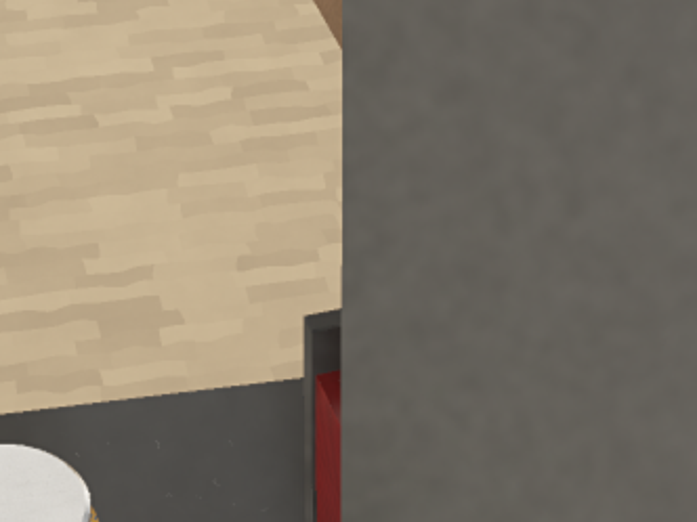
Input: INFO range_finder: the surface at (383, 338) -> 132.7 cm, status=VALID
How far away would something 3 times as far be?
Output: 398.1 cm.
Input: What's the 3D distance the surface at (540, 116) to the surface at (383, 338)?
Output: 30.1 cm.
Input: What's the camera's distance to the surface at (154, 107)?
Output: 355.1 cm.
